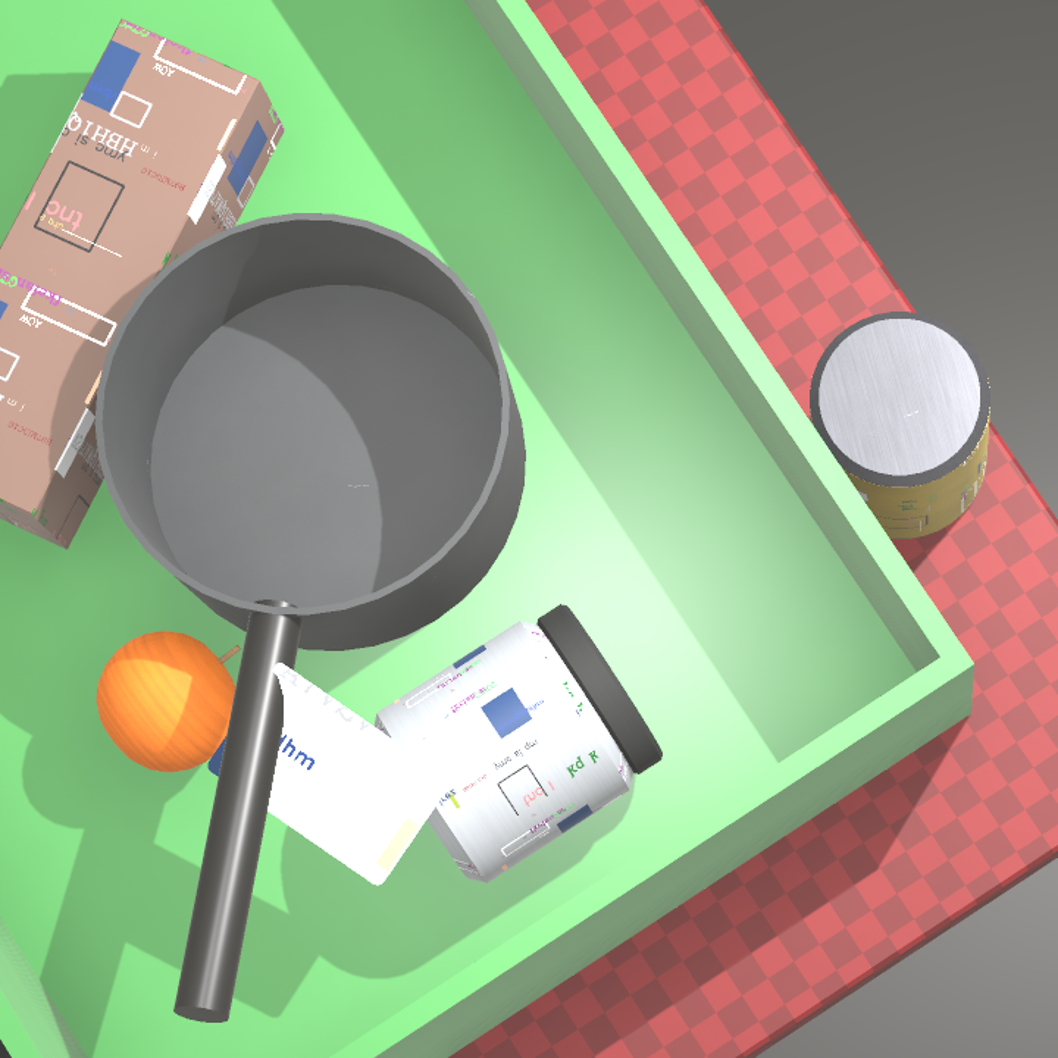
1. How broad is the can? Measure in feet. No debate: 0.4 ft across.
0.4 ft
